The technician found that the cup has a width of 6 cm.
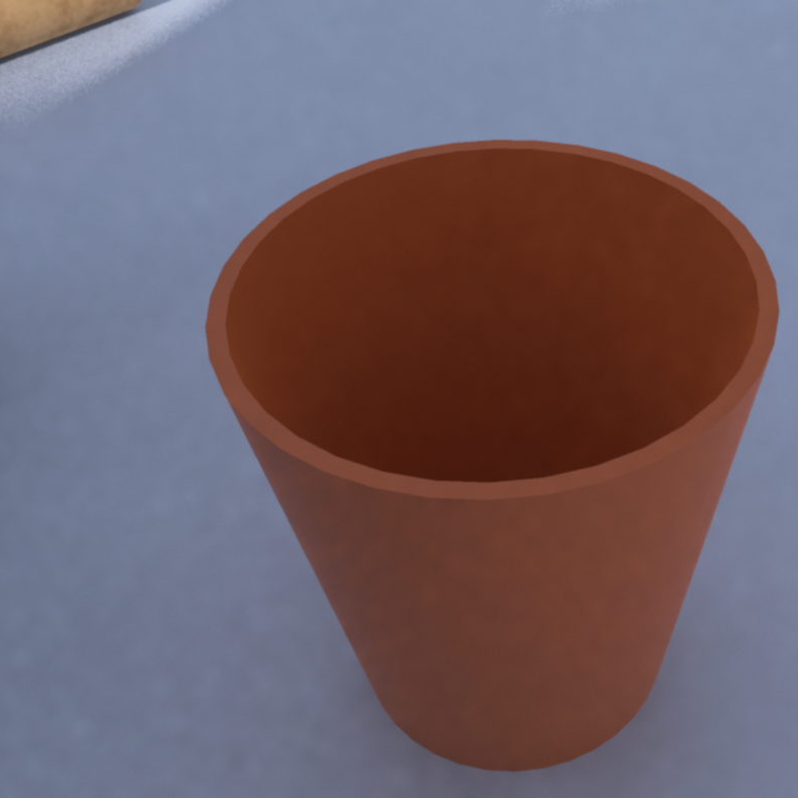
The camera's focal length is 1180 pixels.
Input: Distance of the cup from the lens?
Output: 17.7 cm
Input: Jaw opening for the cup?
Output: 6 cm
